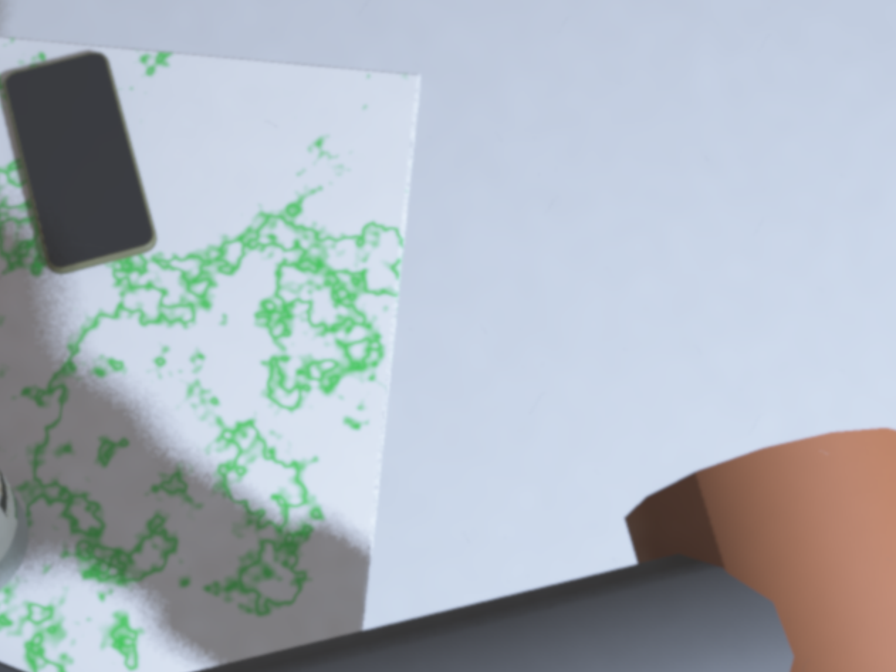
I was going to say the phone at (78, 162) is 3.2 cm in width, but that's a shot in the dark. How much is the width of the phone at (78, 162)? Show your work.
Distance ≈ 118.8 cm
Edges: (26, 176), (132, 149)
Size in pixels = √((132 - 26)² + (176 - 149)²) = 109 px
Focal length ≈ 1930 px
Physical size = distance × size in pixels / focal length = 118.8 × 109 / 1930 = 6.7 cm
